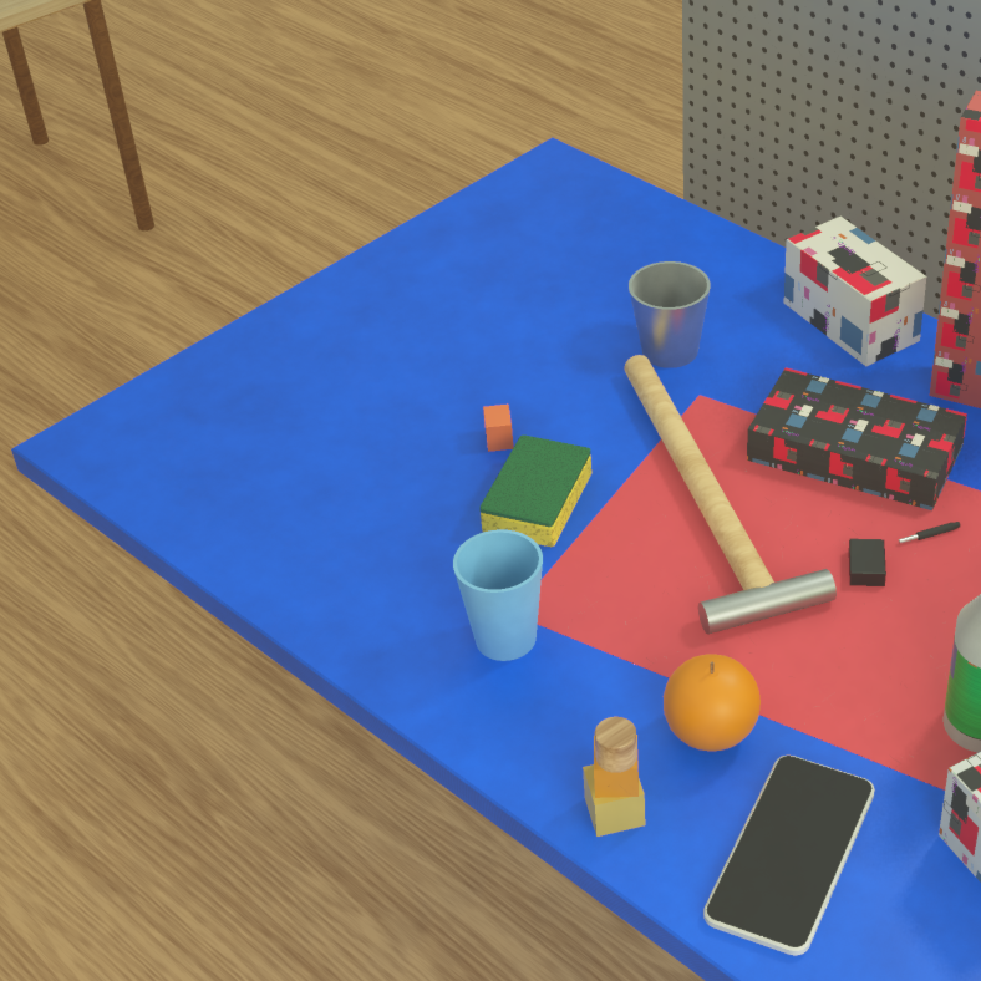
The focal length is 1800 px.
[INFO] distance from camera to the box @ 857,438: 1.57 metres
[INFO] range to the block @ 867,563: 1.49 metres
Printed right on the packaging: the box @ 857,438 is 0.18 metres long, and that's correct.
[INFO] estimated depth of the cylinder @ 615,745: 1.26 metres
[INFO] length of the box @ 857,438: 0.18 metres
